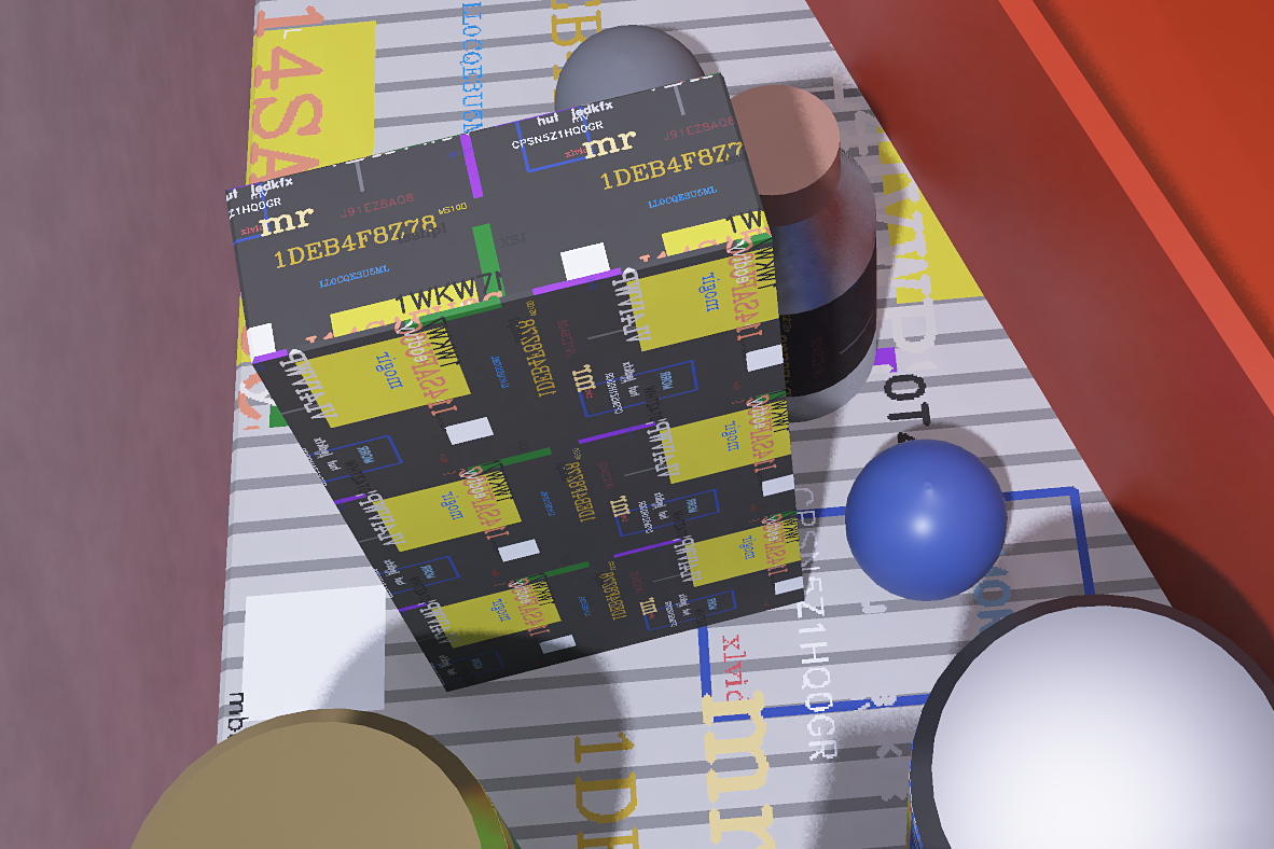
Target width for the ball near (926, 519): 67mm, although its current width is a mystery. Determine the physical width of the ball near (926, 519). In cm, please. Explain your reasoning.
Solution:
Depth ≈ 48.0 cm
Edge pixels: (845, 519), (1007, 519)
Span in the image = 1007 - 845 = 162 px
Focal length ≈ 2000 px
True span = depth * span in the image / focal length = 48.0 * 162 / 2000 = 3.9 cm
